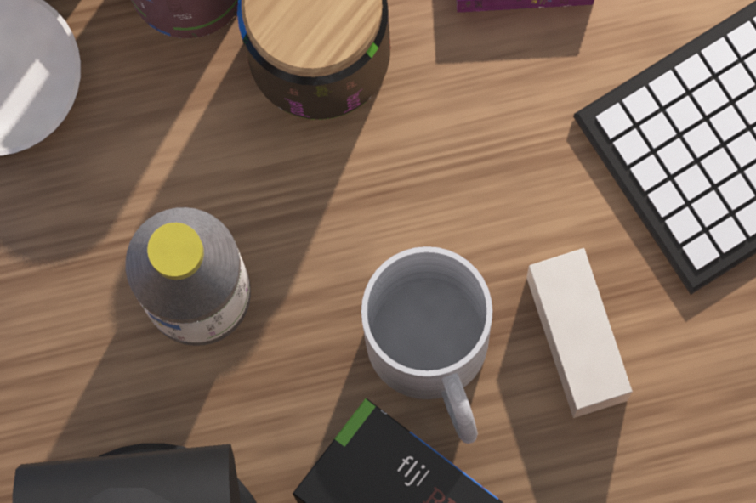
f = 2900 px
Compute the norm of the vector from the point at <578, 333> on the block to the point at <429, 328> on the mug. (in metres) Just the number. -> 0.1
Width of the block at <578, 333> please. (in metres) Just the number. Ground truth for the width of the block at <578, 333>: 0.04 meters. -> 0.04
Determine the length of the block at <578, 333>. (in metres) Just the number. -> 0.1
